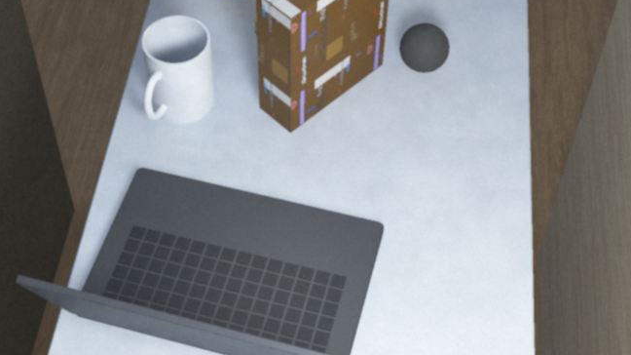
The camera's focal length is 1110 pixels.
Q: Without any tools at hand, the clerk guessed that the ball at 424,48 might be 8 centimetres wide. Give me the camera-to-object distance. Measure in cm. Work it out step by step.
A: Actual span ≈ 6.5 cm
Edge pixels: (402, 36), (446, 59)
Apparent span = √((446 − 402)² + (59 − 36)²) = 50 px
Depth = focal length × actual span ÷ apparent span = 1110 × 6.5 ÷ 50 = 144.3 cm
